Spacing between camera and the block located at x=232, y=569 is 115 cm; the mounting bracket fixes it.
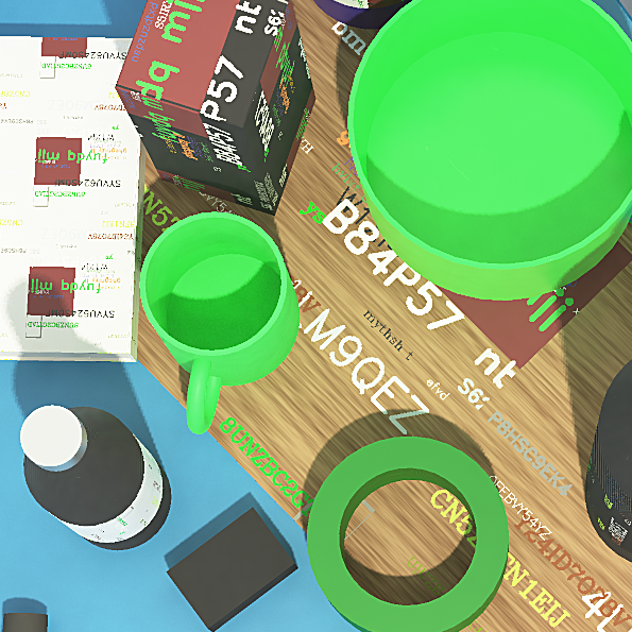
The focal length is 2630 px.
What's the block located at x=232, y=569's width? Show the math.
Depth = 115.0 cm, as given
Opposite edges: (189, 602), (275, 537)
Size in the image = √((275 − 189)² + (602 − 537)²) = 108 px
Physical size = depth × size in the image / focal length = 115.0 × 108 / 2630 = 4.7 cm
